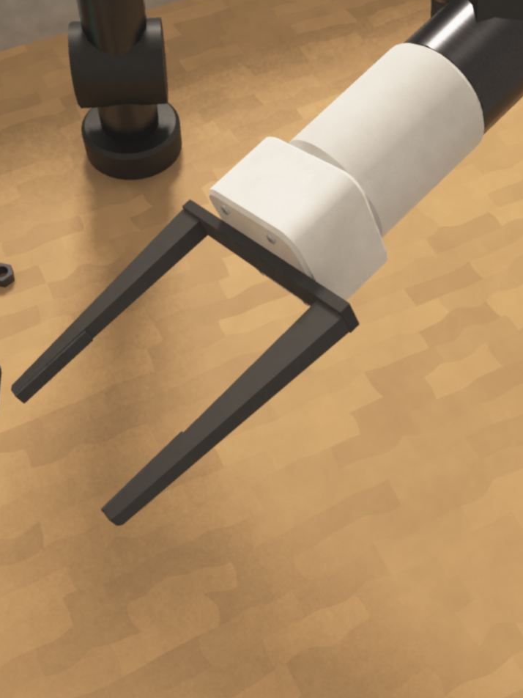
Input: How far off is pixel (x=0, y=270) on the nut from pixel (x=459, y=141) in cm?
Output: Around 48.8 cm, point to point.
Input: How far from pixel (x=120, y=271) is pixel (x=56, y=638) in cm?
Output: Somewhere around 32.5 cm.
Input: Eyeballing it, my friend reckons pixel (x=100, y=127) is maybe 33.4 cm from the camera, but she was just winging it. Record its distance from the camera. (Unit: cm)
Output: About 77.1 cm from the camera.
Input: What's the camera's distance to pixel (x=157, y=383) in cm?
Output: Depth: 65.2 cm.
